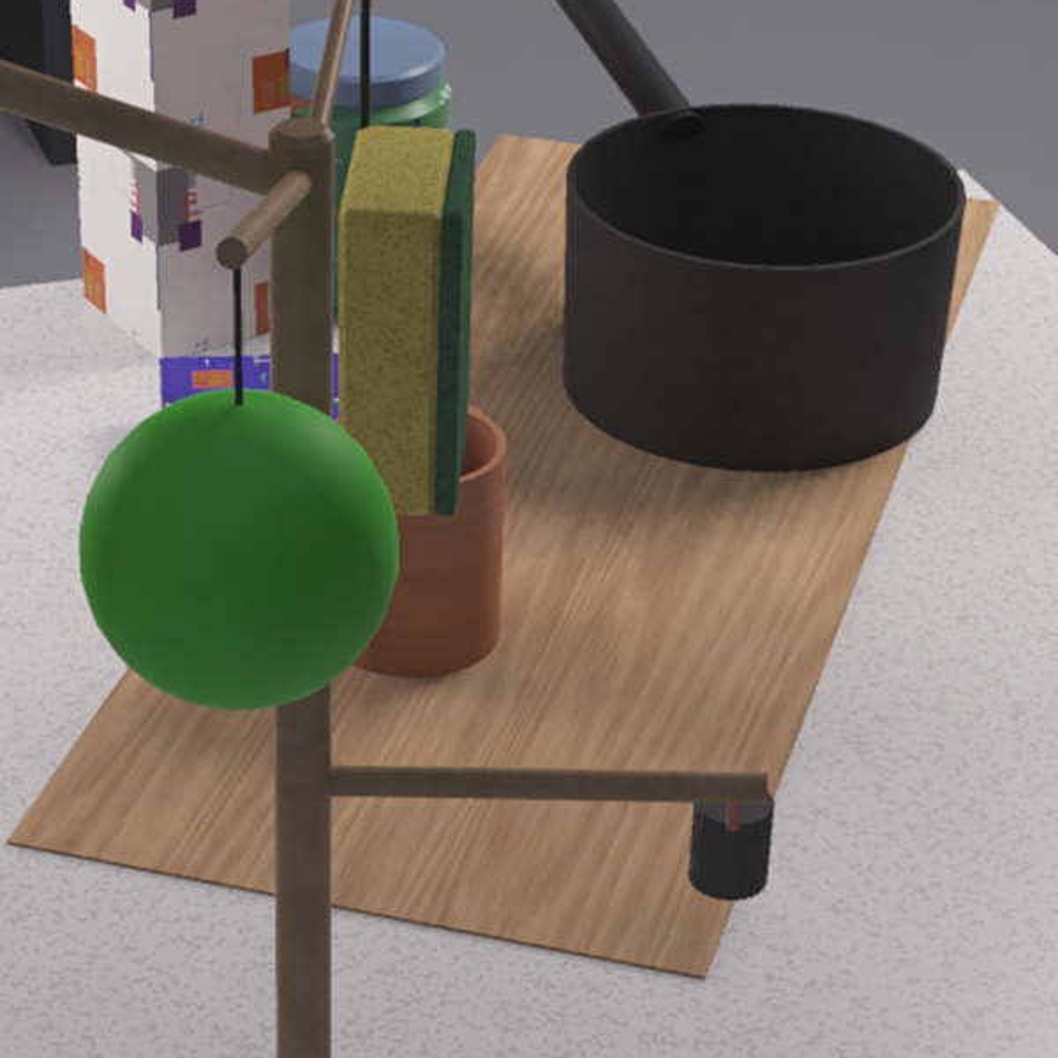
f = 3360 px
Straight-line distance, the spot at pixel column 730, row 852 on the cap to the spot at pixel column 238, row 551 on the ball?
~255 millimeters.
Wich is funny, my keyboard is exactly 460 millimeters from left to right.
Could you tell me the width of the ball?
~65 millimeters.
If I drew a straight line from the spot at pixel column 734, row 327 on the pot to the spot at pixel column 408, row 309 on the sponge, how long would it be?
~472 millimeters.
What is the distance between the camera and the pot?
~1378 millimeters.
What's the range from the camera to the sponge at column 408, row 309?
~930 millimeters.
